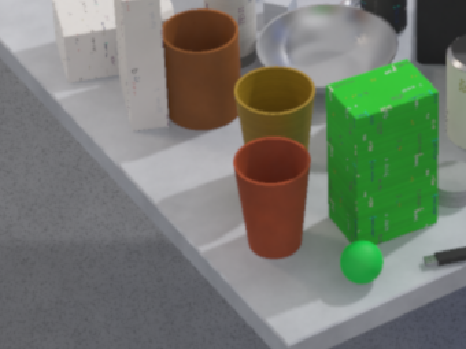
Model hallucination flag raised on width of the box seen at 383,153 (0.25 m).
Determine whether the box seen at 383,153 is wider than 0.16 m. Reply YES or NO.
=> NO
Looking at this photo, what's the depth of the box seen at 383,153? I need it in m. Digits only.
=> 2.45
